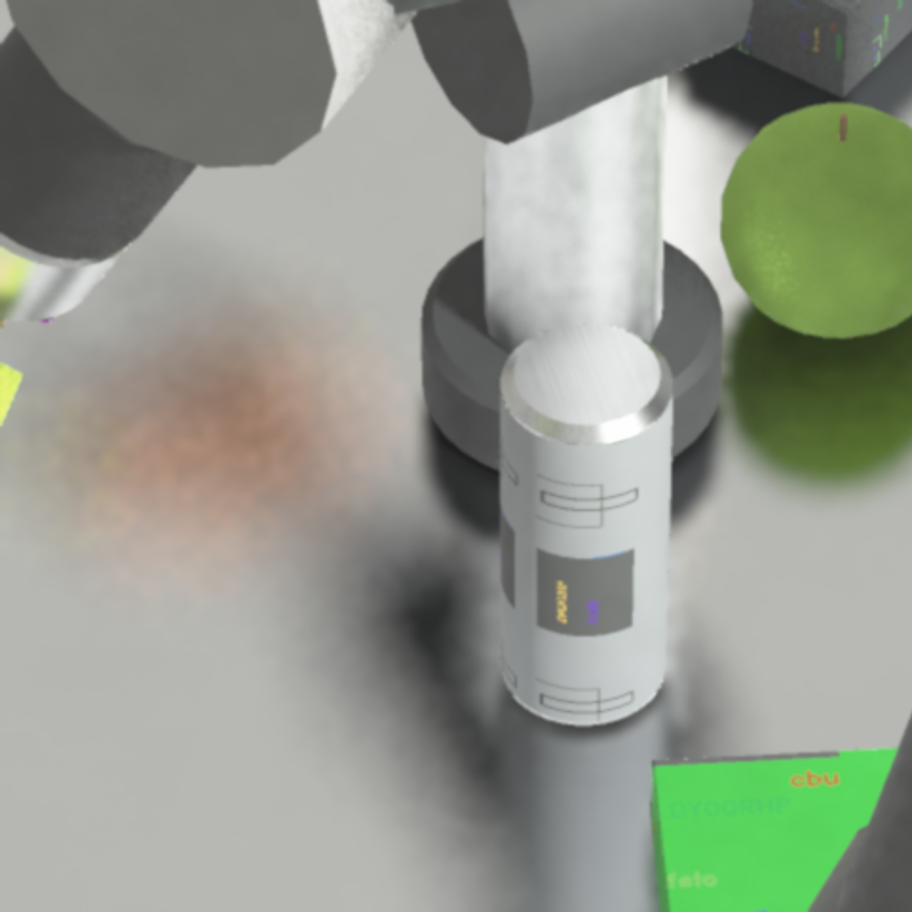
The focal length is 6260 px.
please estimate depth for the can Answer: The can sits about 193 centimeters away.
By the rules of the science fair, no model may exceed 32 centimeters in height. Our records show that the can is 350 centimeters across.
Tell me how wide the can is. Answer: It looks closer to 5 centimeters, so I'd double-check that 350 centimeters.
